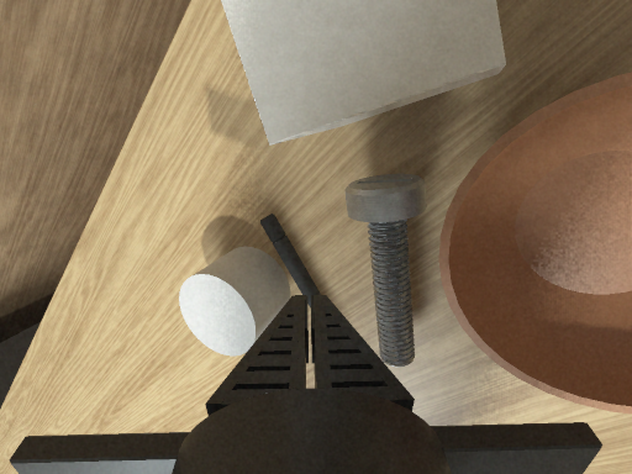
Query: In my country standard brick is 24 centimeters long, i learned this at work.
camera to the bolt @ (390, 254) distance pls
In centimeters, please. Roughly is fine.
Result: approx. 14 centimeters
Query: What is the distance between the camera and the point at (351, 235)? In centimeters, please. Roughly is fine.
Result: approx. 17 centimeters
